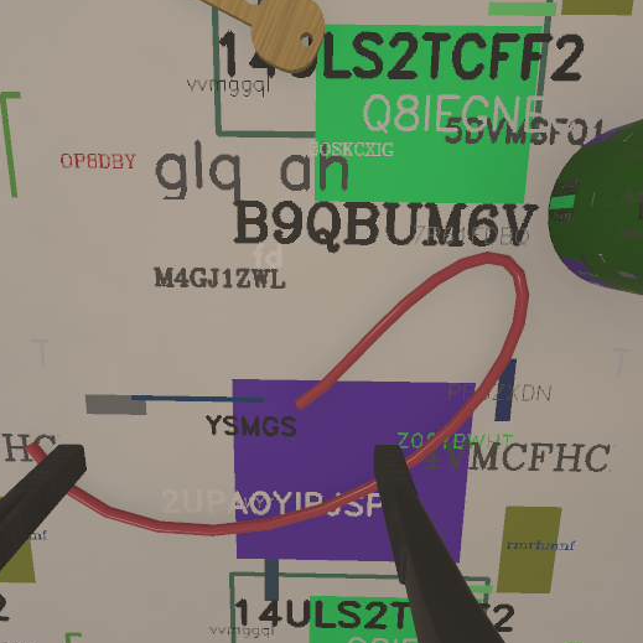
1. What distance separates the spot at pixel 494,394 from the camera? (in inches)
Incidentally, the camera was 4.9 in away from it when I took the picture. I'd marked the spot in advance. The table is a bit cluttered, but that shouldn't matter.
4.9
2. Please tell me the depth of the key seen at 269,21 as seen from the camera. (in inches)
4.1
